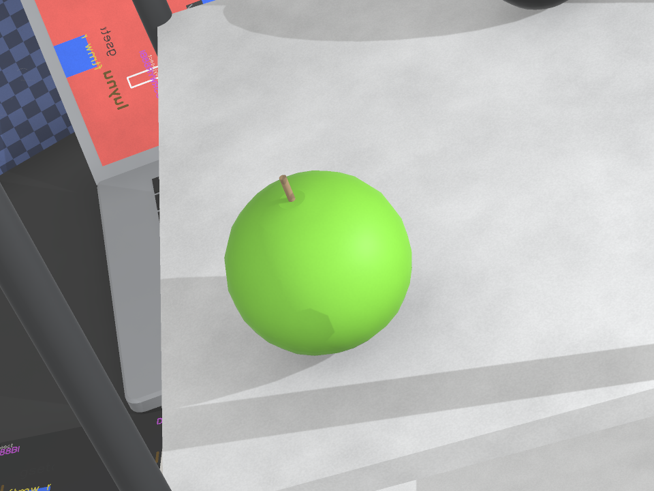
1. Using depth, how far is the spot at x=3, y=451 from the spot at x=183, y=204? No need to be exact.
Approximately 39 centimeters.
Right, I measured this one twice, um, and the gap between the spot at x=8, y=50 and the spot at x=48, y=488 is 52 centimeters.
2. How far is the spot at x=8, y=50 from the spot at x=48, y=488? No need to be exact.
52 centimeters.
